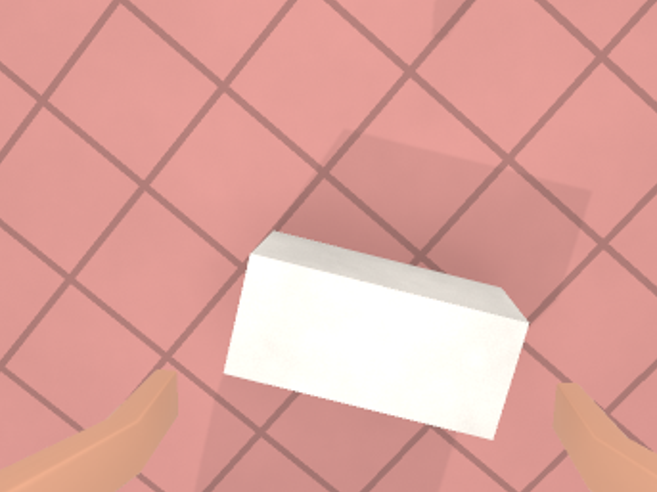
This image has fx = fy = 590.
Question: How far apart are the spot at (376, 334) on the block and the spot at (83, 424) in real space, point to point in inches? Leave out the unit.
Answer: 6.4

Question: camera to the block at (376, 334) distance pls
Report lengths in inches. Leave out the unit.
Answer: 8.6

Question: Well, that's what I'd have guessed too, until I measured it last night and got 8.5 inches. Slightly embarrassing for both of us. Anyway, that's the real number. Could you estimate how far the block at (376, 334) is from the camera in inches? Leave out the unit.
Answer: 8.5

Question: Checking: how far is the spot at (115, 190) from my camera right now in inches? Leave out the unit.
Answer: 10.3

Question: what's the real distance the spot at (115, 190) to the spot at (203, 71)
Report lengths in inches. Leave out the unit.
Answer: 2.6

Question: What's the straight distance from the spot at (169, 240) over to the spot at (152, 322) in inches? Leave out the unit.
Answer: 1.6

